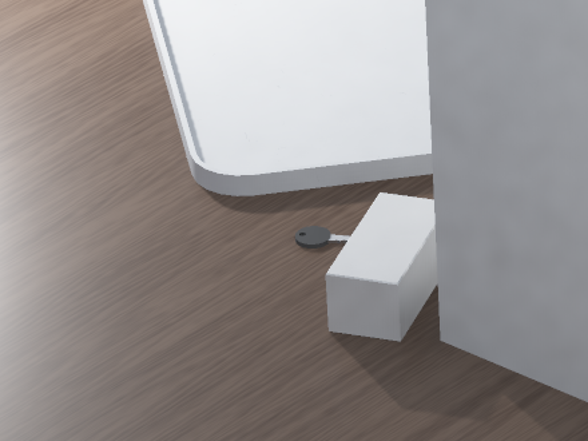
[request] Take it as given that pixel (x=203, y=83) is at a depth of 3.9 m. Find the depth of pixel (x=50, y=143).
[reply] 3.85 m
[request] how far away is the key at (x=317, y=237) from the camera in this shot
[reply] 3.73 m
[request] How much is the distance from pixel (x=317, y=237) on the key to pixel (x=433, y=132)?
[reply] 0.2 m
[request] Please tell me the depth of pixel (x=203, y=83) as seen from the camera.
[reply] 3.9 m
